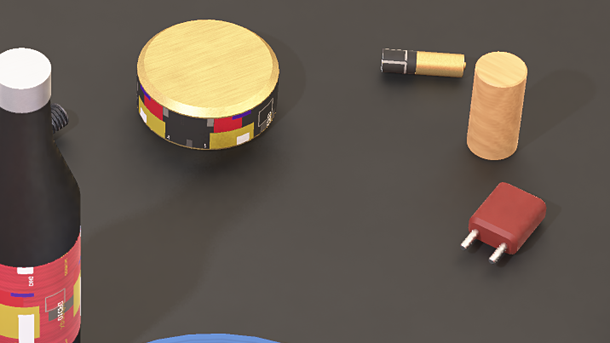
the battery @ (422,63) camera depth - 1.96 m
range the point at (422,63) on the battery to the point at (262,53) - 0.1 m
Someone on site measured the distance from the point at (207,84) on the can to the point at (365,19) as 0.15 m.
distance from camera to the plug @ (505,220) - 1.94 m
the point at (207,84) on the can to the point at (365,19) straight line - 0.15 m
